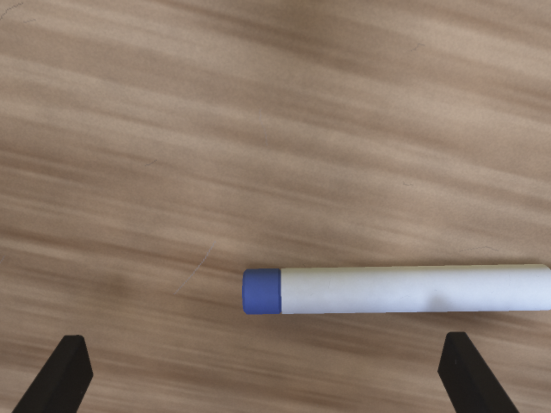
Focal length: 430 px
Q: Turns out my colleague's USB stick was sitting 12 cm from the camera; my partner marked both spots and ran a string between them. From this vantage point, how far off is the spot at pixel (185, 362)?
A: 17.8 cm
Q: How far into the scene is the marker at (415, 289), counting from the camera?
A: 14.2 cm
